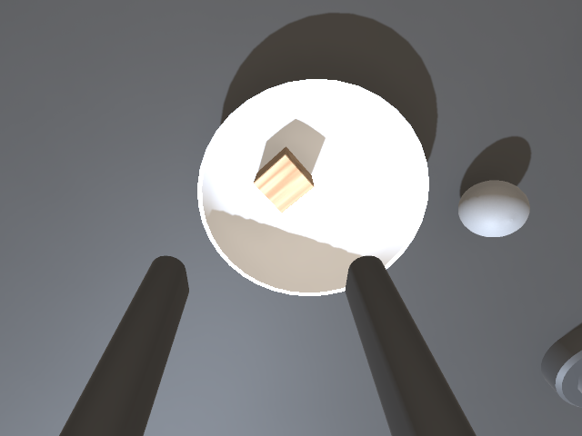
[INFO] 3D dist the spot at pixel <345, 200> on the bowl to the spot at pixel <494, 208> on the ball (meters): 0.09
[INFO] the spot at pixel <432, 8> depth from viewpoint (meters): 0.19
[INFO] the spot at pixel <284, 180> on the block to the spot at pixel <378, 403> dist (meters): 0.28
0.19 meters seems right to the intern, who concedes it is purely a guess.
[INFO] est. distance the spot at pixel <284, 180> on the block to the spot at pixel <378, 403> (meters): 0.28
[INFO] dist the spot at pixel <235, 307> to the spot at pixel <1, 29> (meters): 0.28
